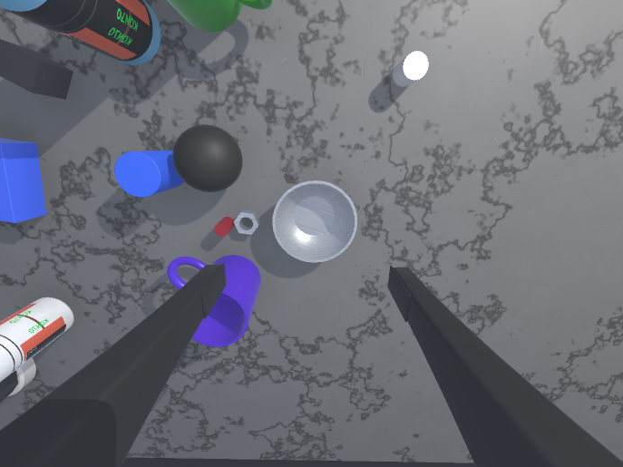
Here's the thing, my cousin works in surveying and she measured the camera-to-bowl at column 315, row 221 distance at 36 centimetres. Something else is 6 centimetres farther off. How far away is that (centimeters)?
42 centimetres
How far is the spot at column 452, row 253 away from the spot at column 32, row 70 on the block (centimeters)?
53 centimetres
